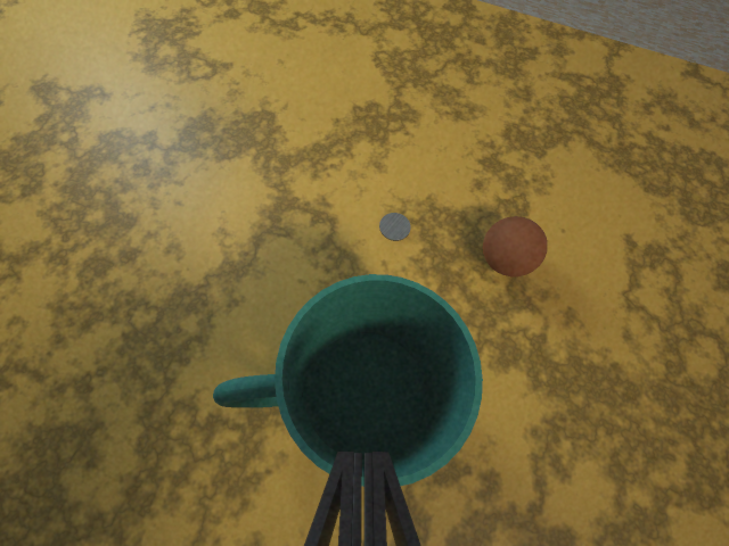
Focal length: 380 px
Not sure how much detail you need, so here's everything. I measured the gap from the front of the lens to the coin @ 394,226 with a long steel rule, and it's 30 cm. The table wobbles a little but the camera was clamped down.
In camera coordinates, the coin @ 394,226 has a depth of 30 cm.
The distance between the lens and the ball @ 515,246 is 25.6 cm.
